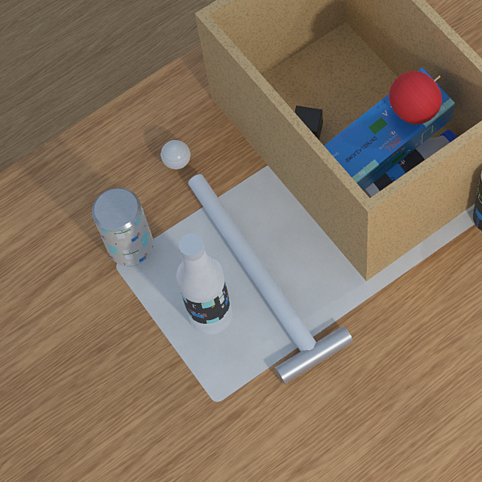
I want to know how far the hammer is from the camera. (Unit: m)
1.7 meters

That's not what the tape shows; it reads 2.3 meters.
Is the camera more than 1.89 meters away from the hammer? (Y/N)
Y

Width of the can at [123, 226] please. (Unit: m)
0.09 meters

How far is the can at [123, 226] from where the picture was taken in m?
2.21 meters

